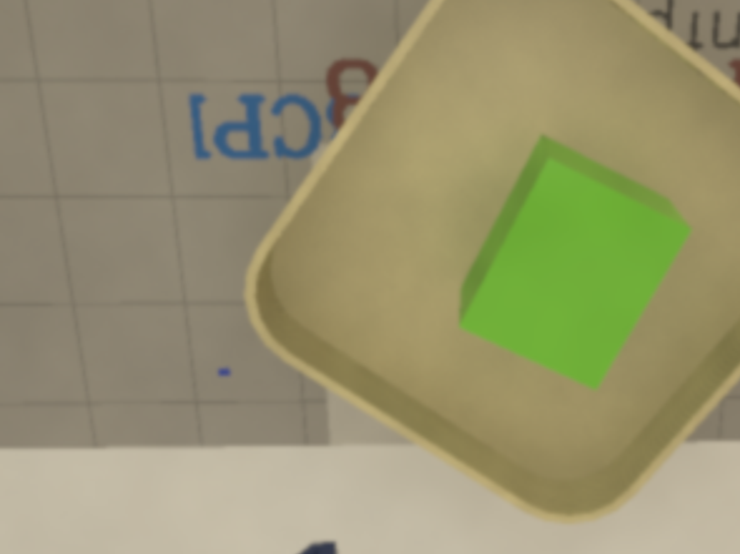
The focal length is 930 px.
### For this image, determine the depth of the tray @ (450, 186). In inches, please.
roughly 10.7in

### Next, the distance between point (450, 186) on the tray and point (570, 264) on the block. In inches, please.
roughly 1.9in

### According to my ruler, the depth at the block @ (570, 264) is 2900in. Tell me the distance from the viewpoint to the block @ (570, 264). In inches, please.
About 9.5in, going by the photo. Is 2900in a typo?

